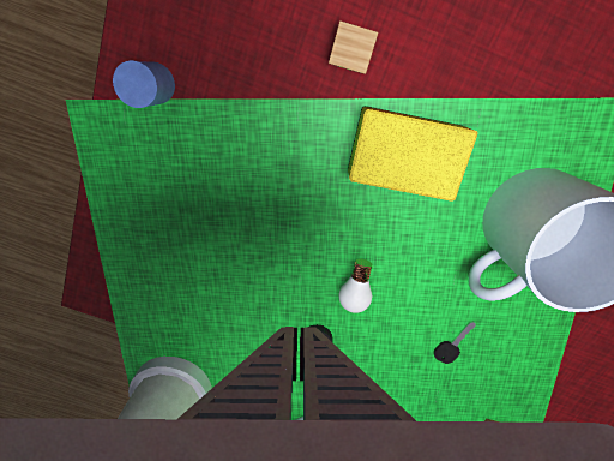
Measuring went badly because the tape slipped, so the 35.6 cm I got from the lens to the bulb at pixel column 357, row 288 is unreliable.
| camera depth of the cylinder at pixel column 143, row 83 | 29.8 cm |
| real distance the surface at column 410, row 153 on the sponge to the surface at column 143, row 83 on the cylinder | 21.1 cm |
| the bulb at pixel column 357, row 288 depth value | 36.8 cm |
